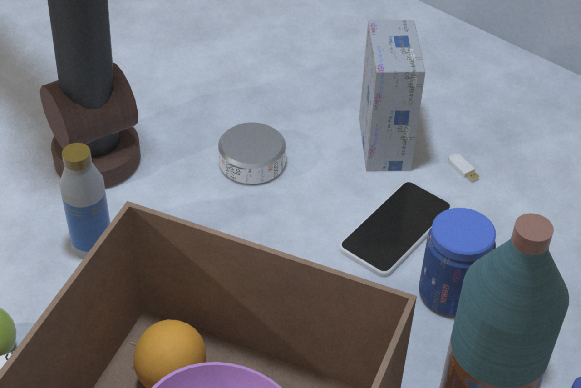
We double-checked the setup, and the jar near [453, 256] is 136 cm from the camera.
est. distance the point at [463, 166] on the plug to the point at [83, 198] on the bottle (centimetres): 64
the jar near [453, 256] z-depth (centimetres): 136
